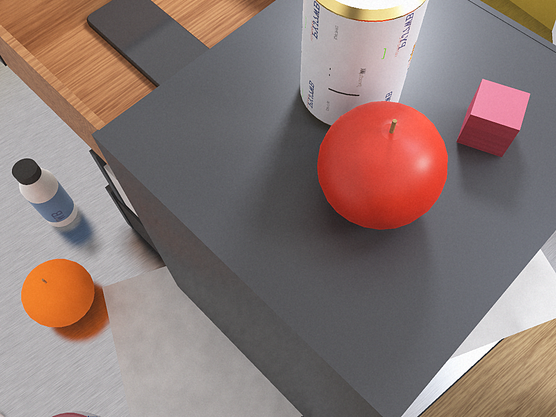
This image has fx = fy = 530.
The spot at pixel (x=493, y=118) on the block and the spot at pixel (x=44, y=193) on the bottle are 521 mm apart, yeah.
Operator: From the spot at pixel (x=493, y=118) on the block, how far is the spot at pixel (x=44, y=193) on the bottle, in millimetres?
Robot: 521 mm
